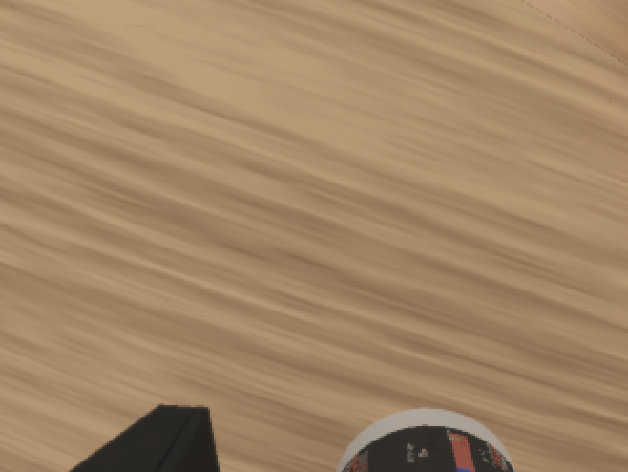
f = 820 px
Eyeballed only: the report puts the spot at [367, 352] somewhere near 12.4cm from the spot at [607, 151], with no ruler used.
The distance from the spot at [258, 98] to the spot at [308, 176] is 2.7cm.
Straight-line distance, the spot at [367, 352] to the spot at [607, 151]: 9.5cm.
